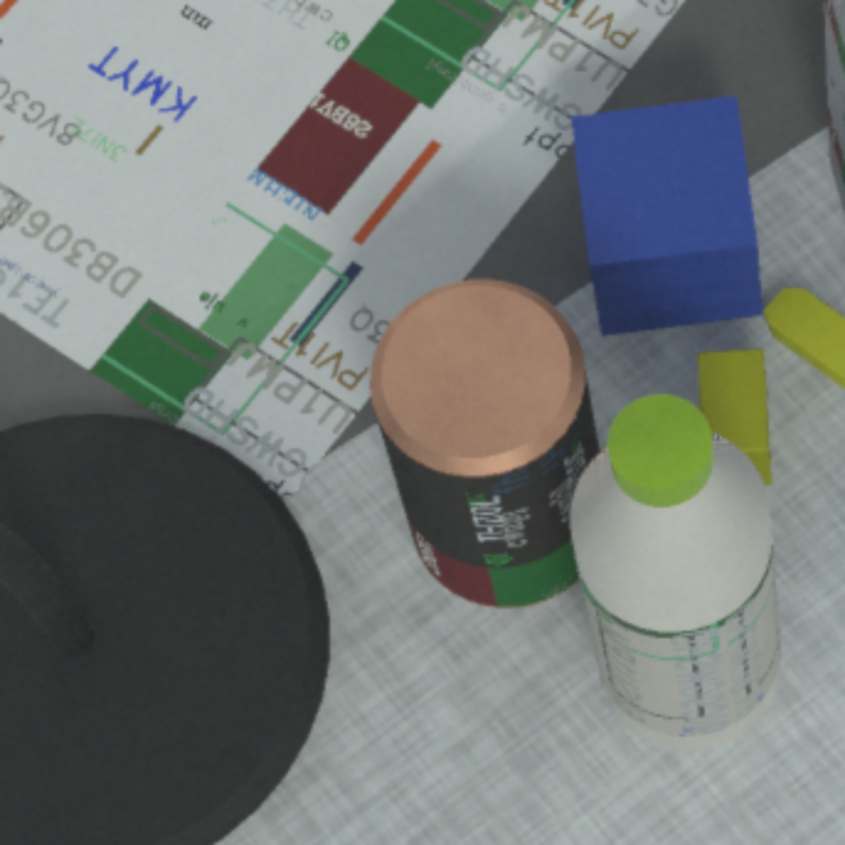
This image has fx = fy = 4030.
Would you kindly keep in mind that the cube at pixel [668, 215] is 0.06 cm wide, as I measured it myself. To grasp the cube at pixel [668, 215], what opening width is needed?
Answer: 0.06 cm can't be right. It looks like about 0.06 meters.
